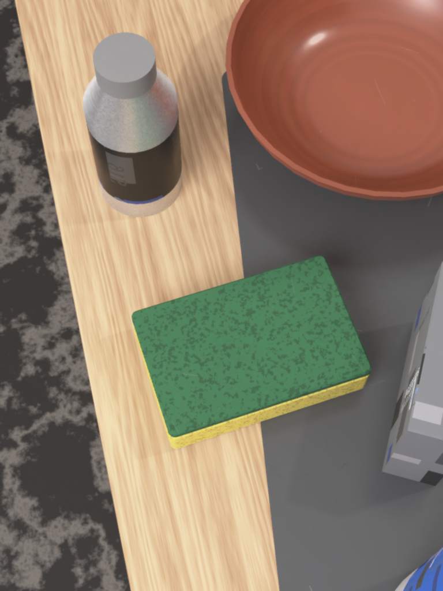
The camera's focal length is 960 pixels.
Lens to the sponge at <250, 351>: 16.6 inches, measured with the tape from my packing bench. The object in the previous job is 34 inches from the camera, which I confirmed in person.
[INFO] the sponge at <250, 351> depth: 16.6 inches.
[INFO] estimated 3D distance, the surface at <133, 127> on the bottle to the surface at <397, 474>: 7.5 inches.
